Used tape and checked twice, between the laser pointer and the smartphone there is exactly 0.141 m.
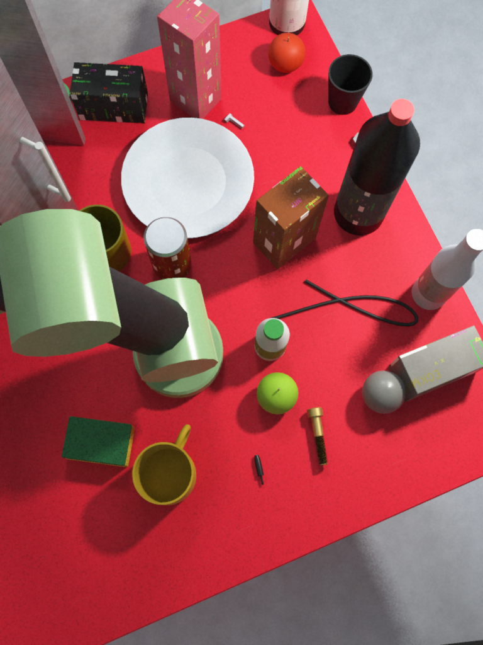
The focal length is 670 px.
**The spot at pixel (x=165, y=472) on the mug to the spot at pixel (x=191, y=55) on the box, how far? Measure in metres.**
0.644

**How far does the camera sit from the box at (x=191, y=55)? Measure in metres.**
1.04

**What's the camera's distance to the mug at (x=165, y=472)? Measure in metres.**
1.042

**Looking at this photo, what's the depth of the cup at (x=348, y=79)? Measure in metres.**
1.206

